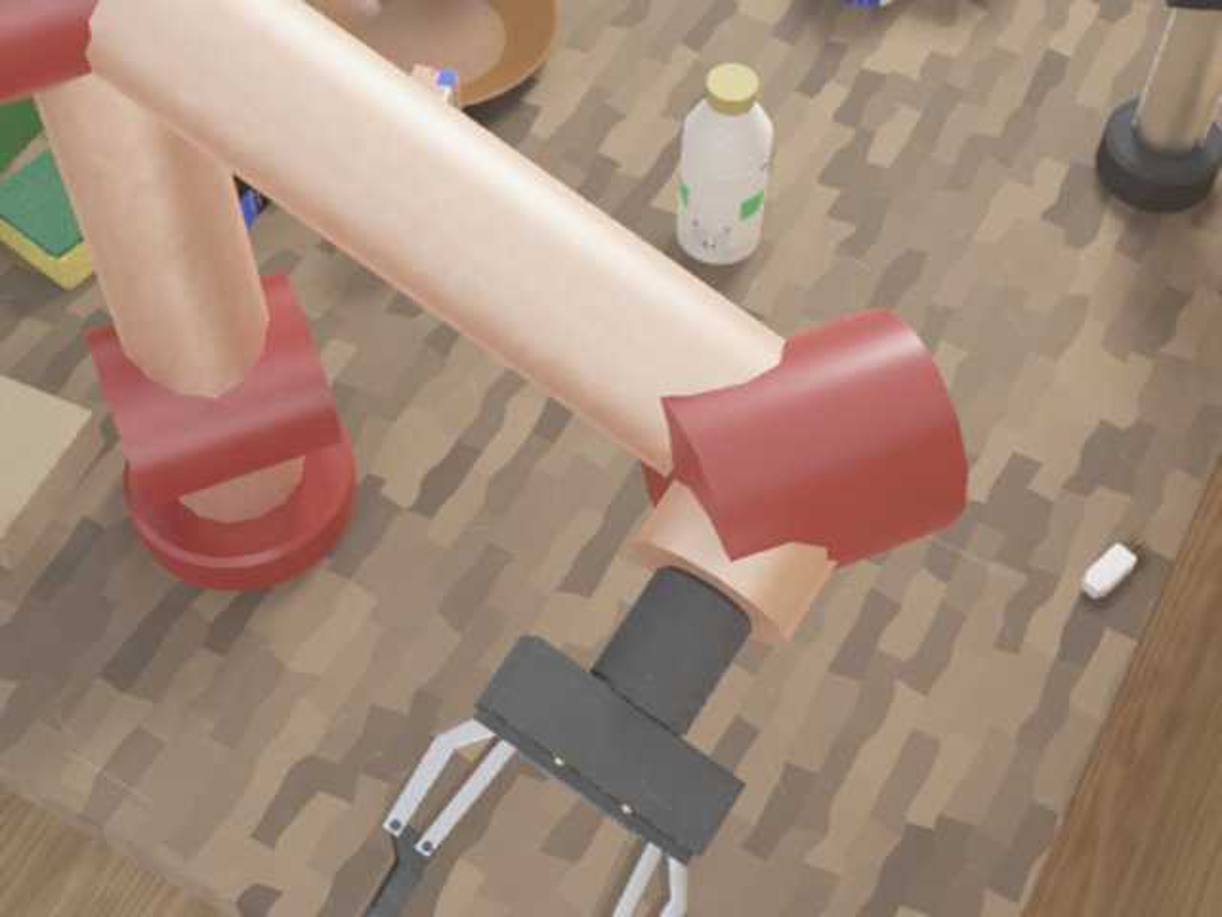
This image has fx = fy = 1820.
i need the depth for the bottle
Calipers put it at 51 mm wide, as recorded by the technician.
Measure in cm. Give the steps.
Physical span ≈ 5.1 cm (given)
Edges: (682, 158), (765, 168)
Apparent span = √((765 - 682)² + (168 - 158)²) = 84 px
Distance = focal length · physical span / apparent span = 1820 · 5.1 / 84 = 110.5 cm
